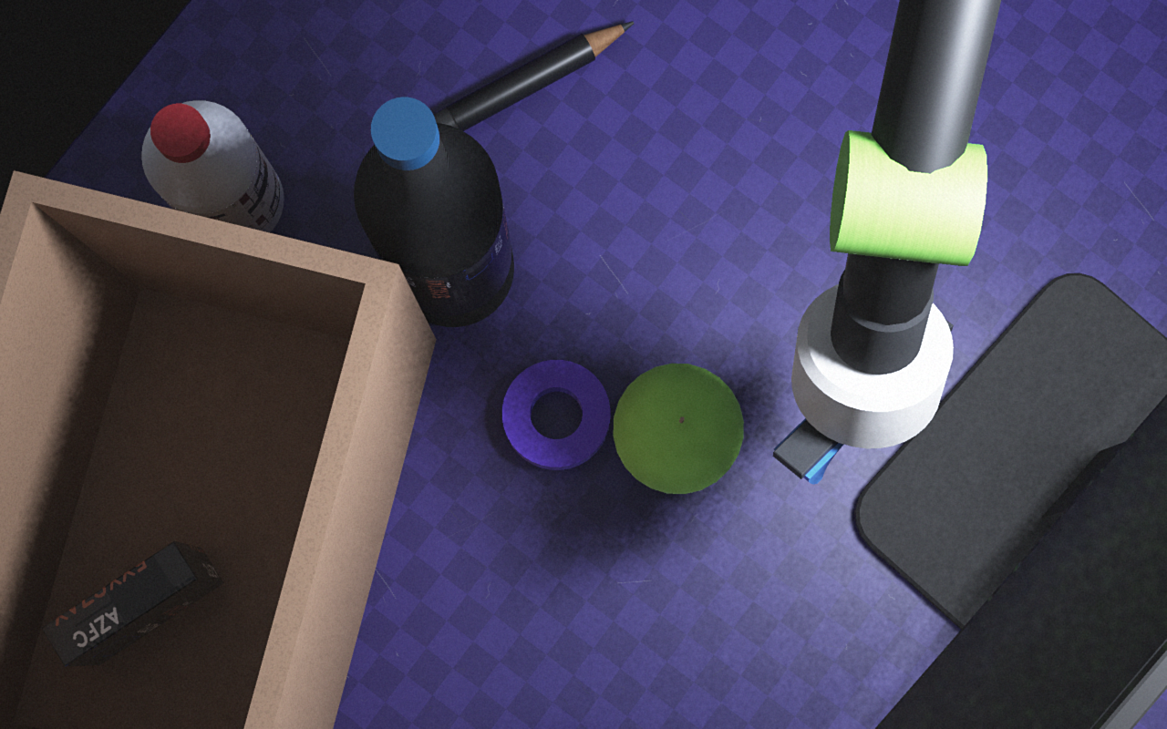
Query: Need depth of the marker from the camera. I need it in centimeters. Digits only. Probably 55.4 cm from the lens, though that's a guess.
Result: 109.8
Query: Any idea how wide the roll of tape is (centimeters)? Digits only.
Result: 6.5
